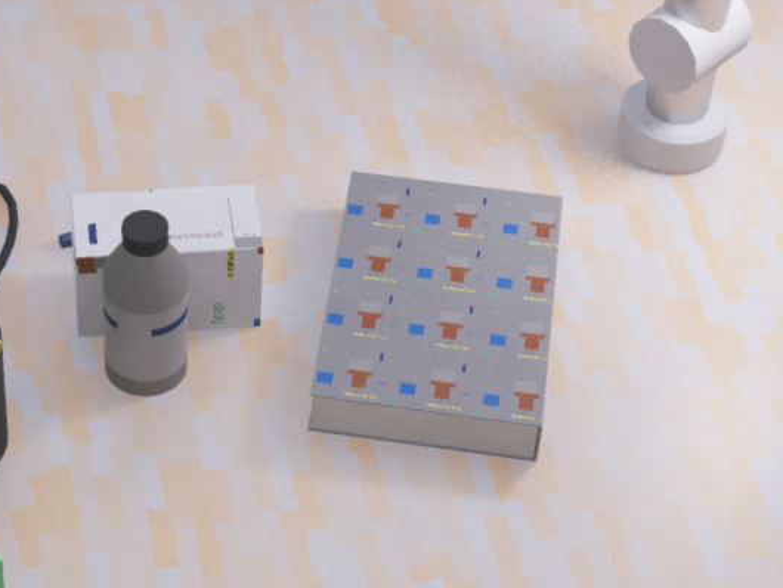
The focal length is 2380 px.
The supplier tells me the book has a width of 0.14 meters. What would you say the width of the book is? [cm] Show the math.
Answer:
True size = 14.0 cm (as stated)
So the width is 14.0 cm.
